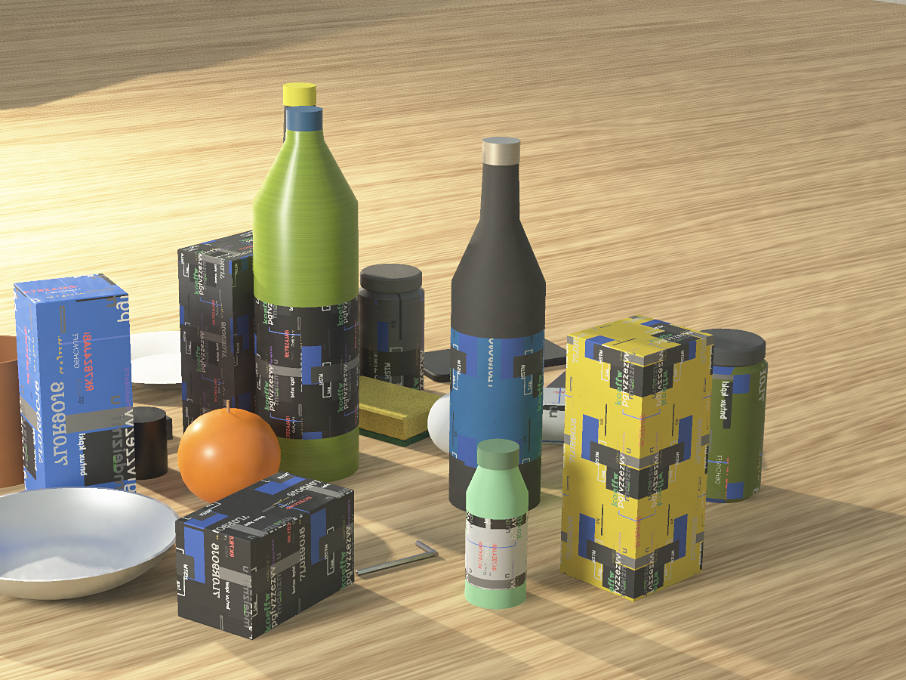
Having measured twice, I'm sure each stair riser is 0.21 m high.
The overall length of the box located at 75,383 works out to 0.17 m.
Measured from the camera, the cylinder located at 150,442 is 1.62 m away.
